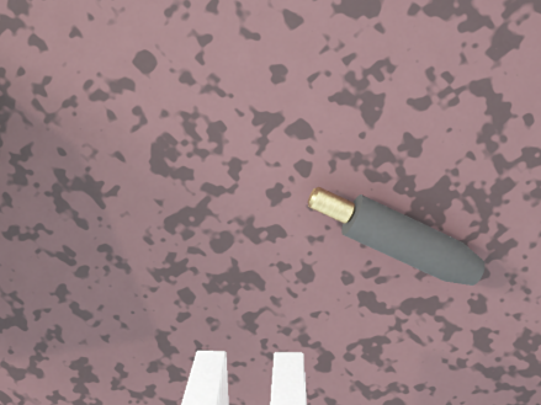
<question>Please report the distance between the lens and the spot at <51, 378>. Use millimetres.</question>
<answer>218 millimetres</answer>
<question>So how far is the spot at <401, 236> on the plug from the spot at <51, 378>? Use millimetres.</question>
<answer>116 millimetres</answer>
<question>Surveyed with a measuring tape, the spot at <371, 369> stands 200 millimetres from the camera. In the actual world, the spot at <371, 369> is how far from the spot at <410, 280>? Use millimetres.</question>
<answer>32 millimetres</answer>
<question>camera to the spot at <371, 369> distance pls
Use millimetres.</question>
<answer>200 millimetres</answer>
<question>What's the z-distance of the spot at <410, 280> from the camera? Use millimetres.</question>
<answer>184 millimetres</answer>
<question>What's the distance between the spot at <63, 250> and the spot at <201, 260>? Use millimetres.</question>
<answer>36 millimetres</answer>
